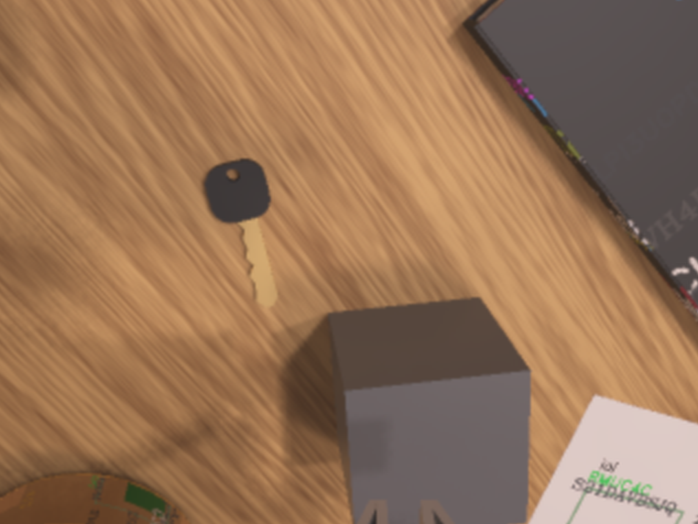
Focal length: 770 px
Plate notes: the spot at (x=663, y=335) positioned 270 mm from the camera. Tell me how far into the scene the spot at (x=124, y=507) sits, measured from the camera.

~249 mm.

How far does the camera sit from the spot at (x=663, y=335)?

270 mm.

